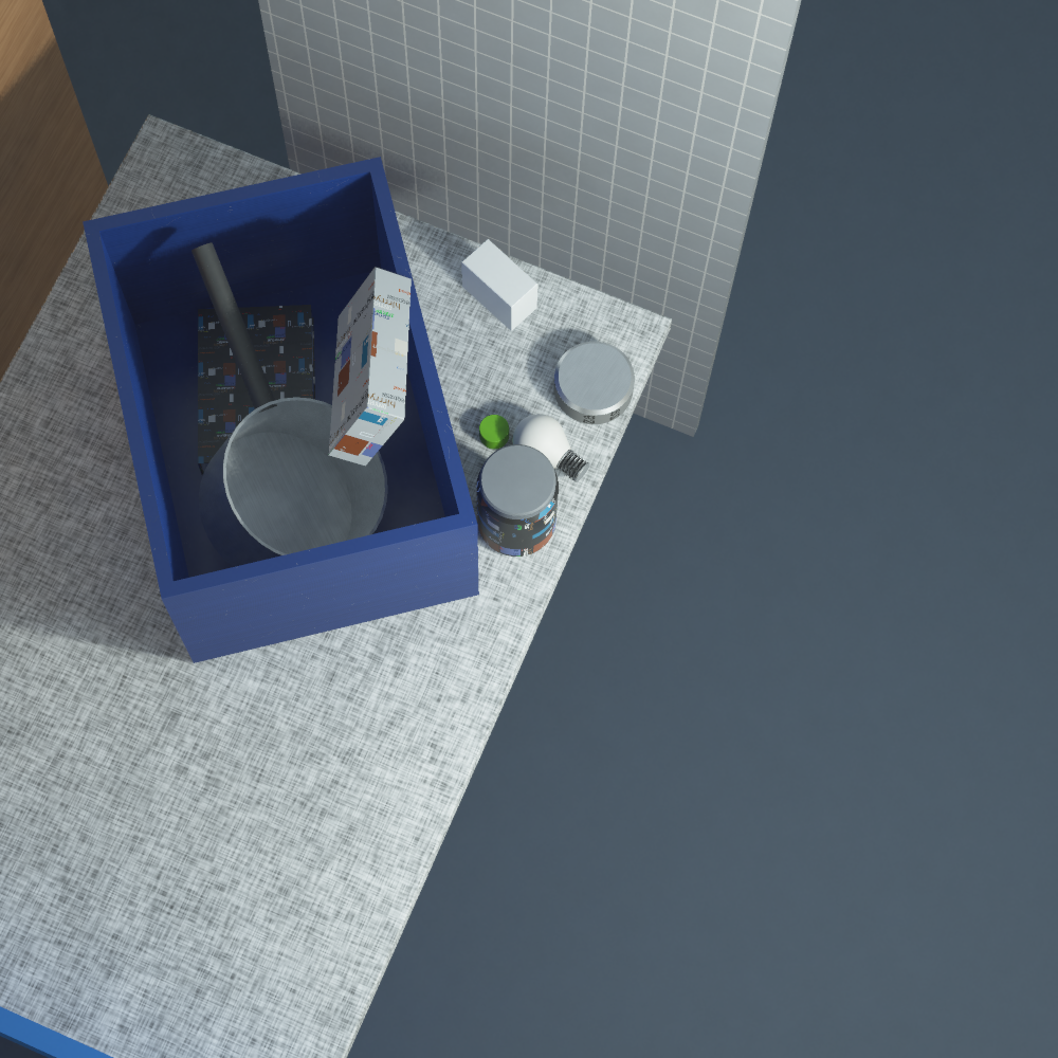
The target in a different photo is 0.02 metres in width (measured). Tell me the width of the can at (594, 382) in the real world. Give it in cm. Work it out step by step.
Distance from the camera ~ 221.8 cm
Edge pixels: (554, 383), (634, 383)
Size in pixels = 634 - 554 = 80 px
Focal length ~ 2100 px
Actual size = distance from the camera * size in pixels / focal length = 221.8 * 80 / 2100 = 8.4 cm
